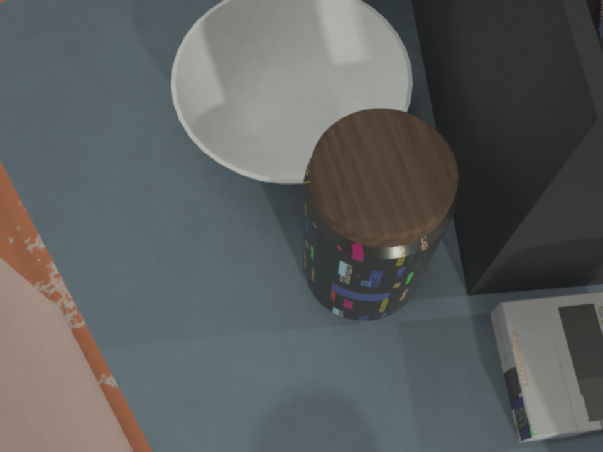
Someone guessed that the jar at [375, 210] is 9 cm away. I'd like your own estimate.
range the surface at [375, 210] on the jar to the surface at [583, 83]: 11 cm
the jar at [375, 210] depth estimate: 33 cm
